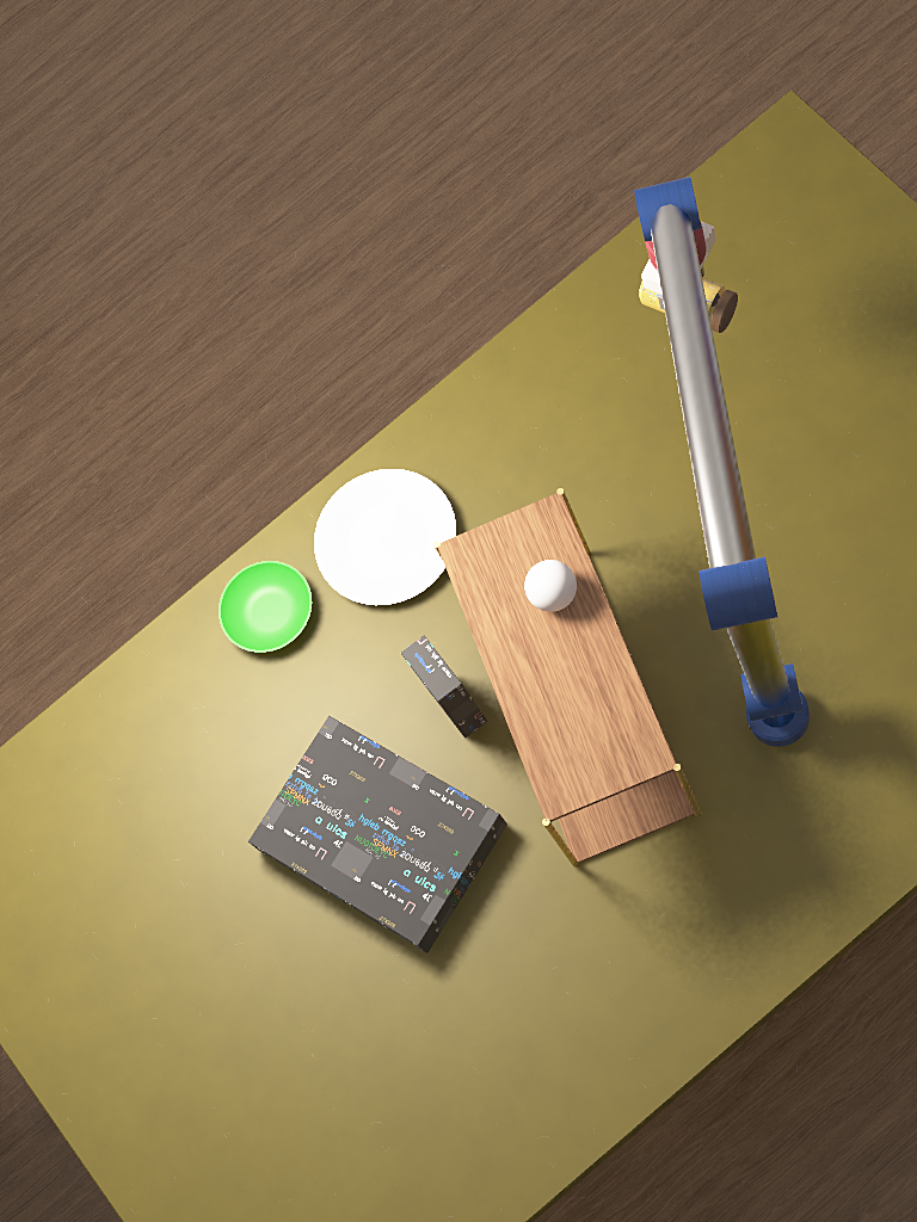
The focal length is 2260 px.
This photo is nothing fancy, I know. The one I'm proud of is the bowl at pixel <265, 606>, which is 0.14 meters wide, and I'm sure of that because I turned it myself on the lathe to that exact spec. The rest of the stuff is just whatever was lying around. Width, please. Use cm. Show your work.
Actual size = 14.0 cm (your figure)
No estimate is needed, so the answer is 14.0 cm.
